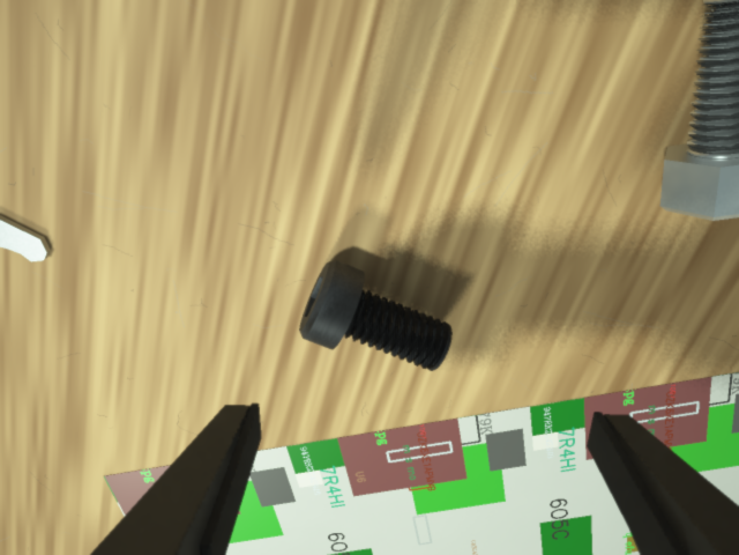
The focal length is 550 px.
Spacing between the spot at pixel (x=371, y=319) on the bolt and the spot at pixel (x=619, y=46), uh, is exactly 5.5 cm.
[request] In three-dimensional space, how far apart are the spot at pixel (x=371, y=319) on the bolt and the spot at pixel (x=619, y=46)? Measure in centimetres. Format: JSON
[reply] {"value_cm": 5.5}
